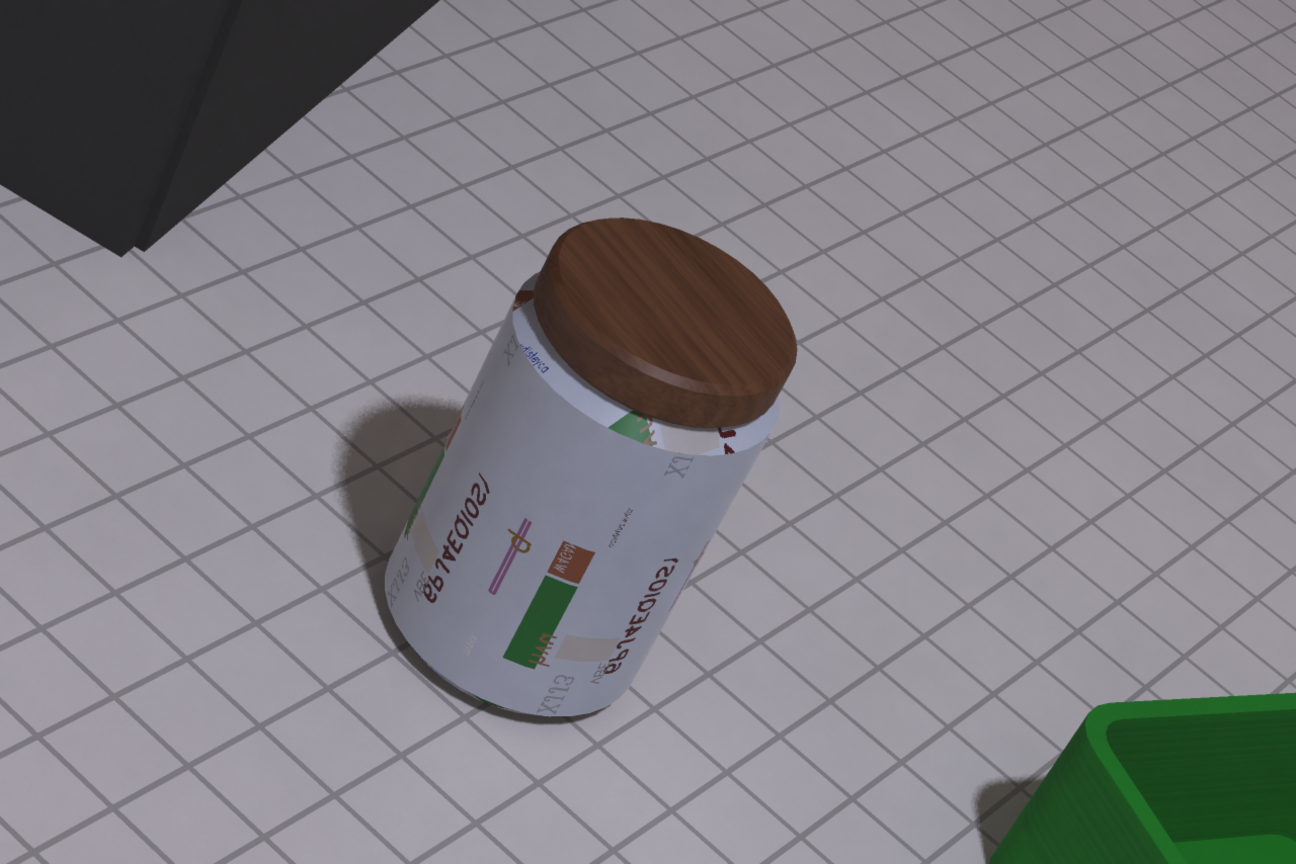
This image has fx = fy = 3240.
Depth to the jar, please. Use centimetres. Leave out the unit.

83.6

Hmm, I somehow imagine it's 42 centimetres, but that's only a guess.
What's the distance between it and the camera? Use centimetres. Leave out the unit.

83.6

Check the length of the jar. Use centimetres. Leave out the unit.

13.9

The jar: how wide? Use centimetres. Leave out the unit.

7.5

